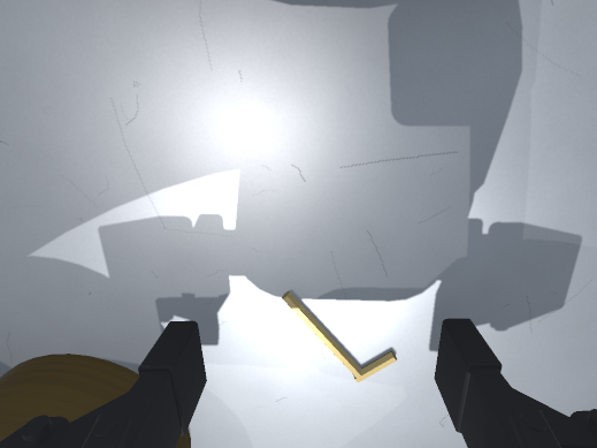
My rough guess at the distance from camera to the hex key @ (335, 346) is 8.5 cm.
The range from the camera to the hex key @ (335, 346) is 11.6 cm.
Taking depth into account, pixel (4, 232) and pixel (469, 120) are 15.7 cm apart.
